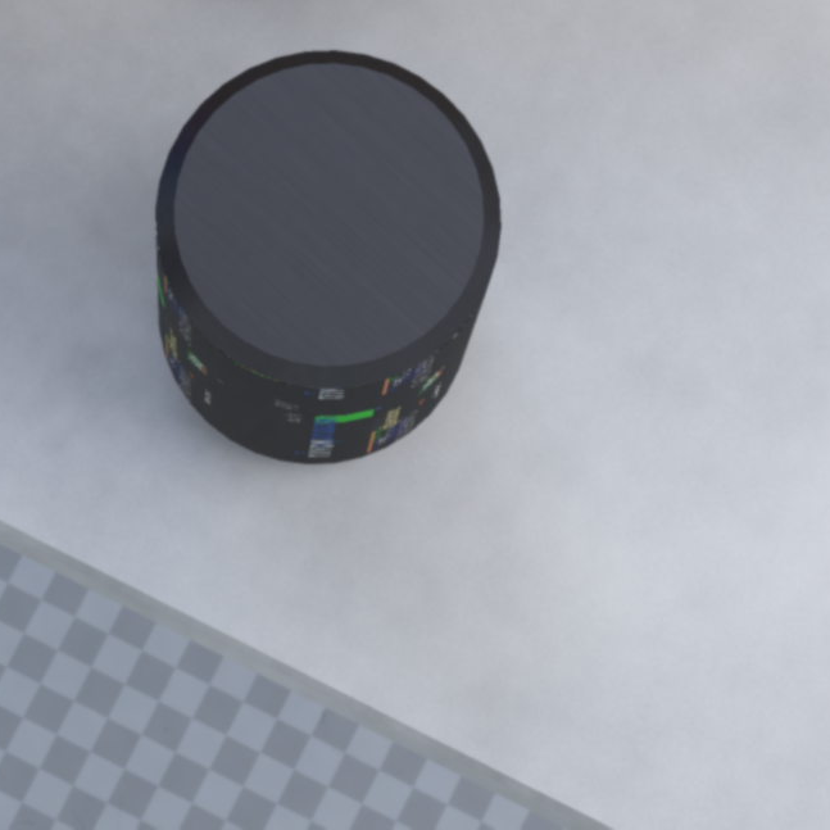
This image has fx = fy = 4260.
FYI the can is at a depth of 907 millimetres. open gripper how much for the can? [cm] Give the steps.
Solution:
Depth = 90.7 cm (given)
Edges: (157, 257), (497, 257)
Apparent span = 497 − 157 = 340 px
True span = depth × apparent span / focal length = 90.7 × 340 / 4260 = 7.2 cm
